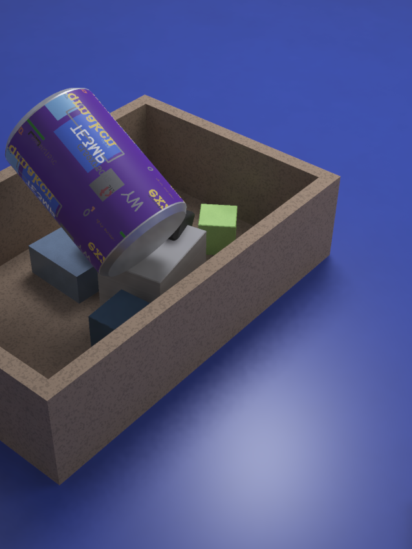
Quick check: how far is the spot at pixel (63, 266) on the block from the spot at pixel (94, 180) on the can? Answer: about 11.5 cm
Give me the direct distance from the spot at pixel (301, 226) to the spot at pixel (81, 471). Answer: about 24.1 cm
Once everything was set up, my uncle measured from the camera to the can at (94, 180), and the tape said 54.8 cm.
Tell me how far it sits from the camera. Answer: 54.8 cm
